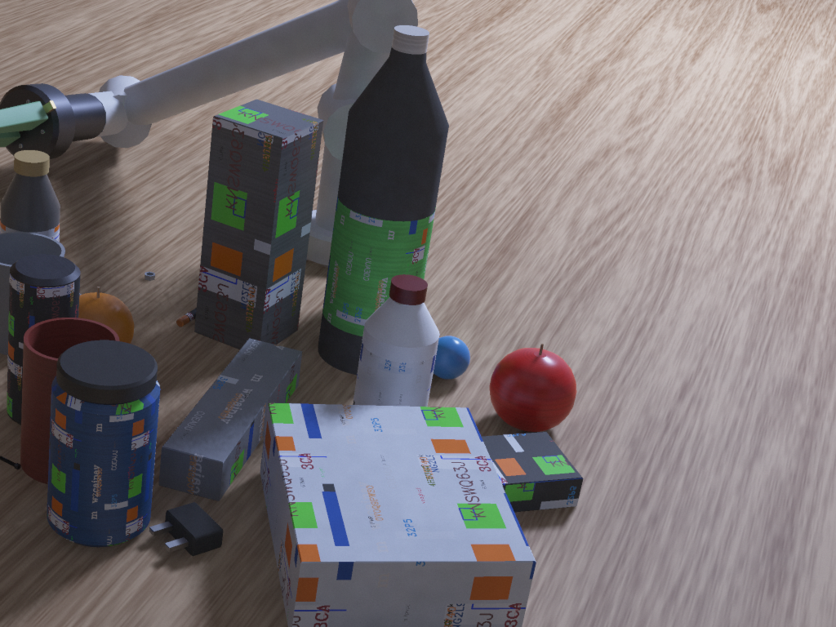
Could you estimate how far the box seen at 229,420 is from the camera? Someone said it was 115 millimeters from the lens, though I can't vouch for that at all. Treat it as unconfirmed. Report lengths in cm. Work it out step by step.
Real size ~ 5.7 cm
Edges: (201, 398), (260, 438)
Size in the image = sqrt((260 - 201)**2 + (438 - 398)**2) = 71 px
Focal length ~ 1430 px
Distance from the camera = focal length * real size / size in the image = 1430 * 5.7 / 71 = 114.8 cm
